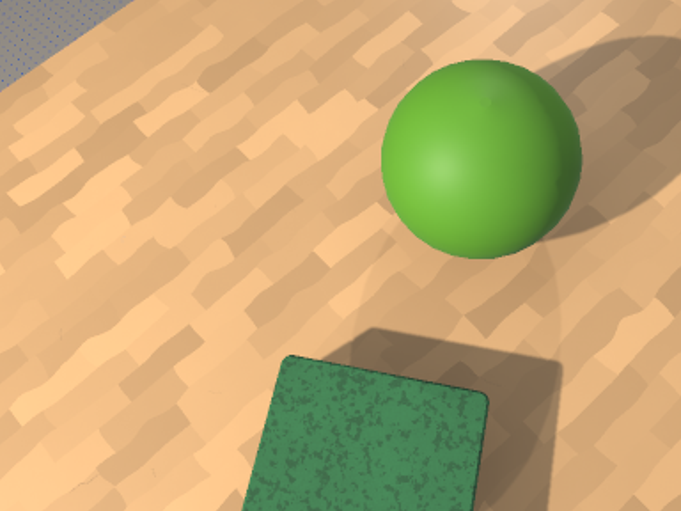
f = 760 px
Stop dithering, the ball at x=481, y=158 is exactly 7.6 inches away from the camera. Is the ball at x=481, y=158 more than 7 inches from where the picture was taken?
Yep

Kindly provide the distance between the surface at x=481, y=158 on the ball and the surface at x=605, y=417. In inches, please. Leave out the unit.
3.4

